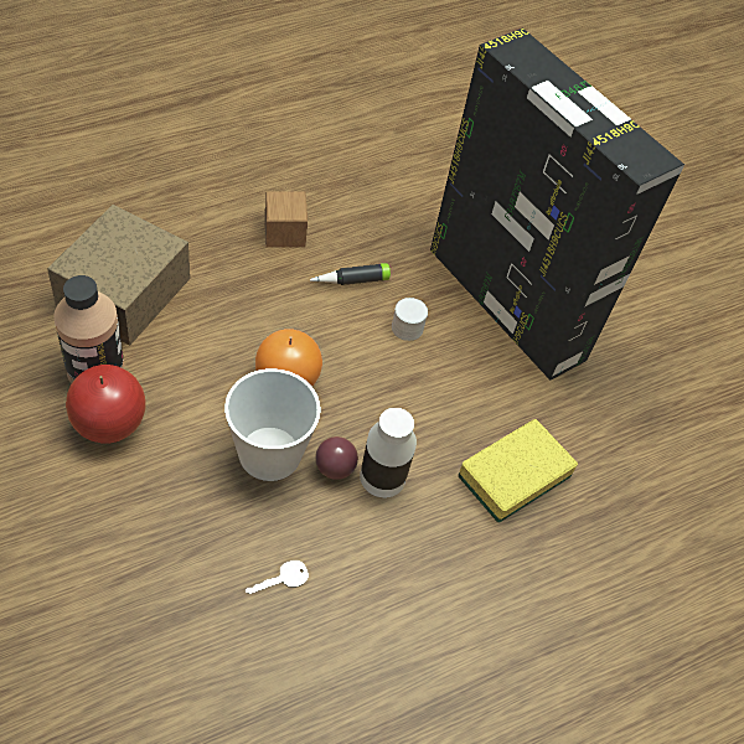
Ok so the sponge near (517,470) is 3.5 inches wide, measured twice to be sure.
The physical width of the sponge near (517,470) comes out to 3.5 inches.
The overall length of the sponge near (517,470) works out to 5.3 inches.
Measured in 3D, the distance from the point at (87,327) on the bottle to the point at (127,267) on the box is 6.3 inches.
